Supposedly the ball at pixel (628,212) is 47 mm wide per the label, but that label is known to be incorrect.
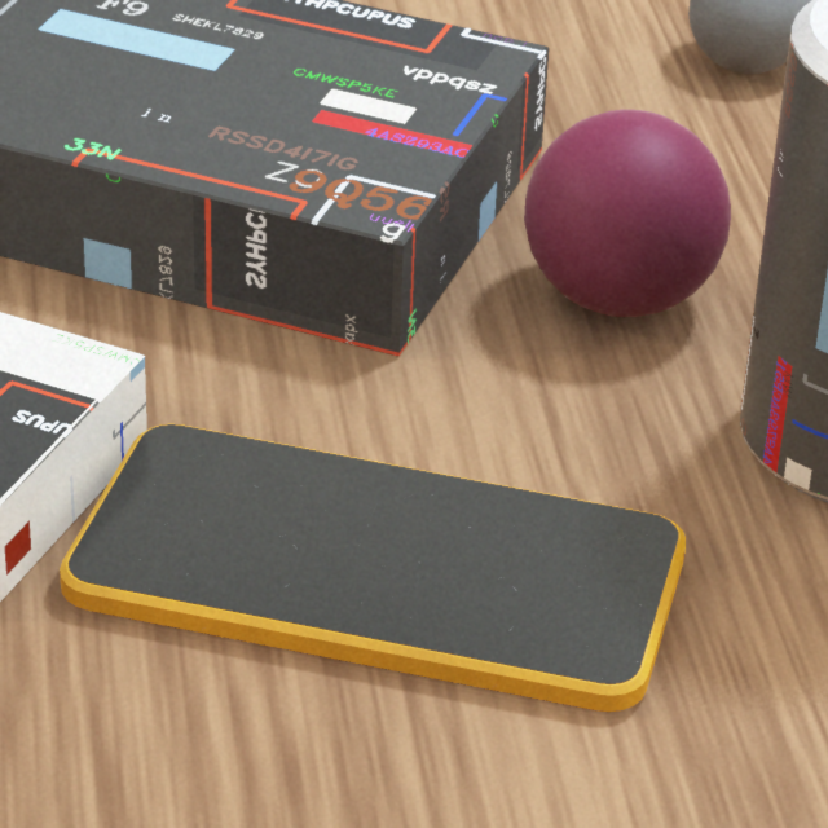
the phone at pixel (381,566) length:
140 mm.
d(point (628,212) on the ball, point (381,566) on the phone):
127 mm.
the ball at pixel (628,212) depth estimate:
690 mm.
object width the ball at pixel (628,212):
56 mm.
